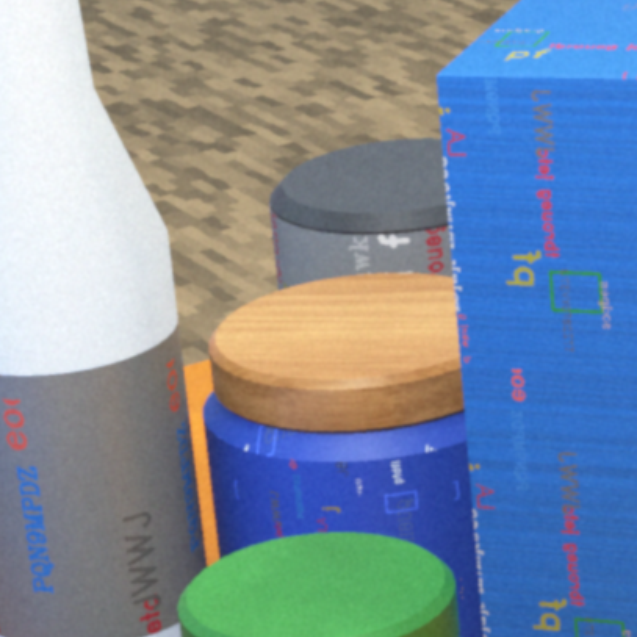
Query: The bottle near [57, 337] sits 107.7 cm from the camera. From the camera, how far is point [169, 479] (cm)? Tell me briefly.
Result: 111.1 cm.
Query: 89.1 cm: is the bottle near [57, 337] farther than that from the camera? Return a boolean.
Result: True
